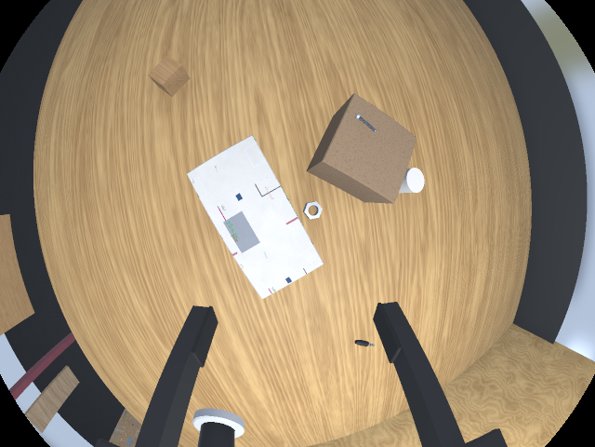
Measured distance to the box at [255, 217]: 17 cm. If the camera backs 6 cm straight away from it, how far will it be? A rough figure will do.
23 cm
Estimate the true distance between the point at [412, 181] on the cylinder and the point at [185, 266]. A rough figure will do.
24 cm
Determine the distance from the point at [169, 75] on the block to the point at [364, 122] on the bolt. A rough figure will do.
18 cm
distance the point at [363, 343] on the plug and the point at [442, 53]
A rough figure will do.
47 cm
